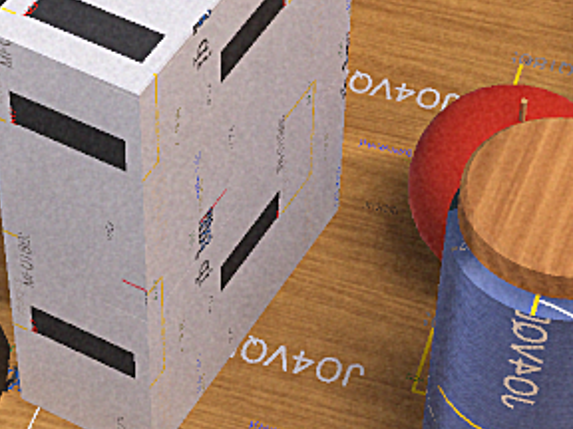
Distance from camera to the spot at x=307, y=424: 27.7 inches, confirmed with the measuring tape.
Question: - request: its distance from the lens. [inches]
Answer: 27.7 inches

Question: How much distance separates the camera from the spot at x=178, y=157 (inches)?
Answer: 24.1 inches

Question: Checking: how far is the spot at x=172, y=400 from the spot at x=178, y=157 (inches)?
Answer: 4.1 inches

